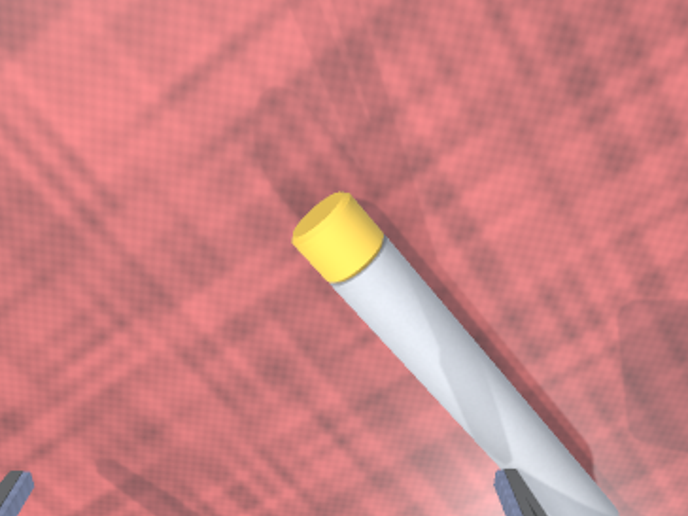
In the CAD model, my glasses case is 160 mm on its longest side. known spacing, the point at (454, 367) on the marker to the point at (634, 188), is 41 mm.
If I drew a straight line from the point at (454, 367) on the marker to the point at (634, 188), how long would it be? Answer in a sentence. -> The point at (454, 367) on the marker and the point at (634, 188) are 41 mm apart.
